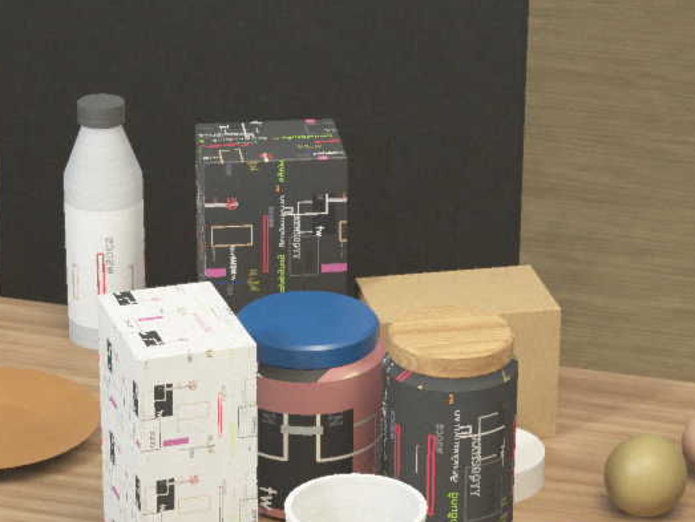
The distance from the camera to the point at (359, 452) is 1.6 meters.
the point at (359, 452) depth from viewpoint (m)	1.6
